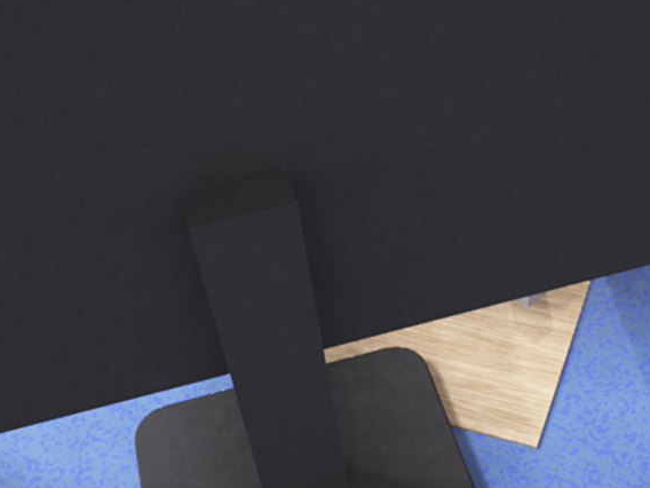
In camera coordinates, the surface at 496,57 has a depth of 53.7 centimetres.
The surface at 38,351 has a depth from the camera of 60.4 centimetres.
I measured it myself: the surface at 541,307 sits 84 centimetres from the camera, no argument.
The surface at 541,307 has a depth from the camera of 84 centimetres.
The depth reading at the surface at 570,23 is 53.6 centimetres.
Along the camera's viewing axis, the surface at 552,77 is 55.7 centimetres out.
